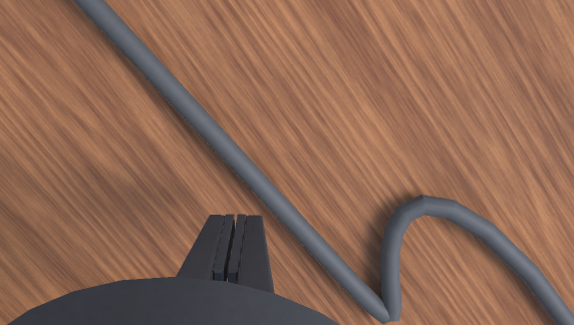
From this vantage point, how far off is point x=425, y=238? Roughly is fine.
Roughly 16cm.
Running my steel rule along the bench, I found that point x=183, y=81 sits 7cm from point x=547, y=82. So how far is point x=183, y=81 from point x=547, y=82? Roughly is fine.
You said it's 7cm.
